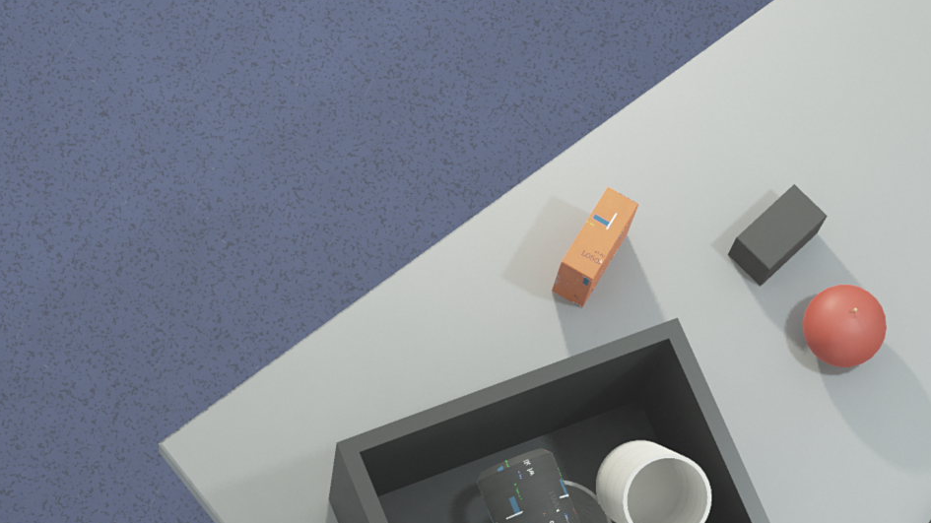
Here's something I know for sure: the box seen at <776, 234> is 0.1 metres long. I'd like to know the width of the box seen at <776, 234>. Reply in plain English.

The true width of the box seen at <776, 234> is 0.05 metres.

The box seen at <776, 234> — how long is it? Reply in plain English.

The span of the box seen at <776, 234> along its longest direction is 0.1 metres.

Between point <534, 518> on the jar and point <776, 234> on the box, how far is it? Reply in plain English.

Measured in 3D, the distance from point <776, 234> on the box to point <534, 518> on the jar is 0.48 metres.

